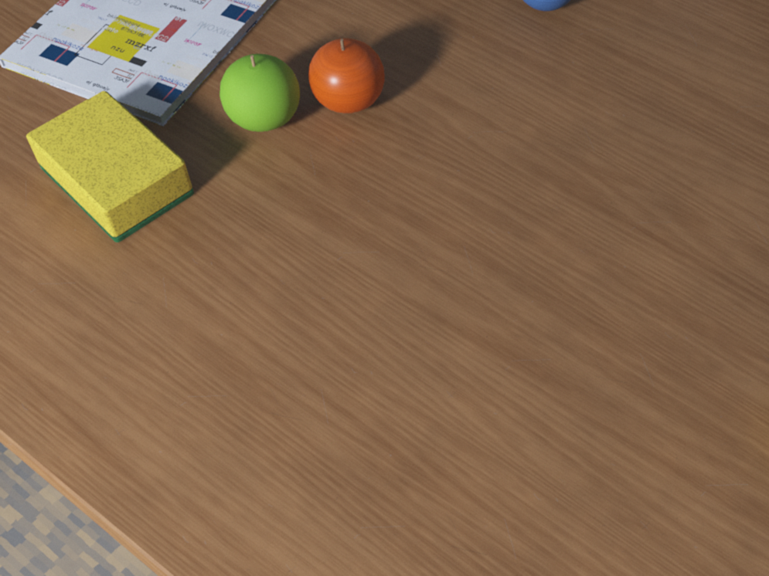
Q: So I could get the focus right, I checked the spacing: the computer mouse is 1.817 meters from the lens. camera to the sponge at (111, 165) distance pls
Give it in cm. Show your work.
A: Real size ≈ 11.7 cm
Endpoints: (61, 114), (162, 214)
Size in the image = √((162 - 61)² + (214 - 114)²) = 142 px
Focal length ≈ 1150 px
Depth = focal length · real size / size in the image = 1150 · 11.7 / 142 = 94.8 cm
